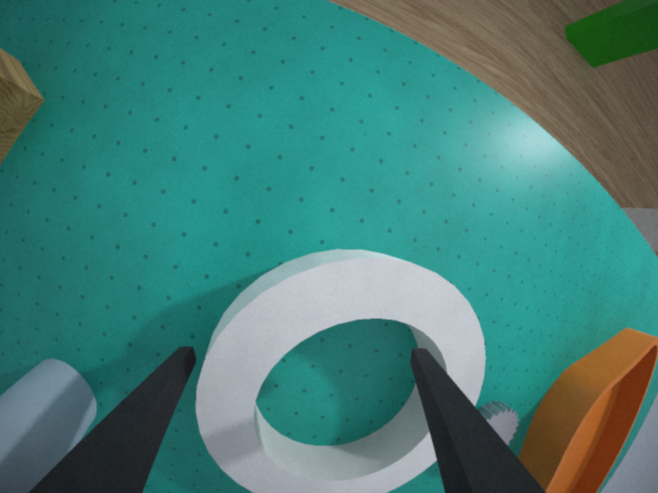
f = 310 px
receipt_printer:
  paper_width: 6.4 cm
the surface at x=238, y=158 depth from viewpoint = 10.5 cm
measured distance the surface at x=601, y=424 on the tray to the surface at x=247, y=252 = 41.1 cm
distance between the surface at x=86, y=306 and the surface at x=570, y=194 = 25.9 cm
